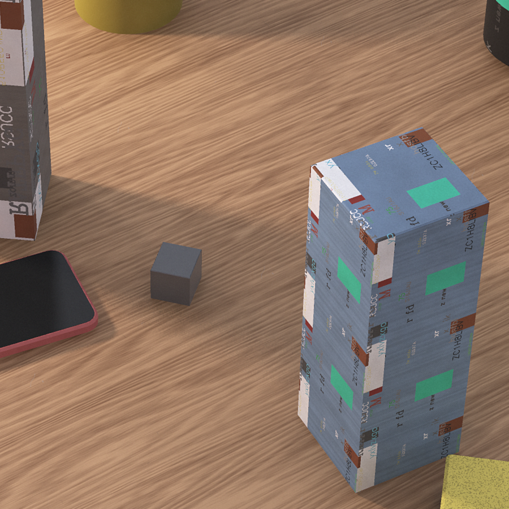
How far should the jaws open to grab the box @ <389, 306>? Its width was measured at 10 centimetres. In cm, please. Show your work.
True size = 10.0 cm (as stated)
No estimate is needed, so the answer is 10.0 cm.
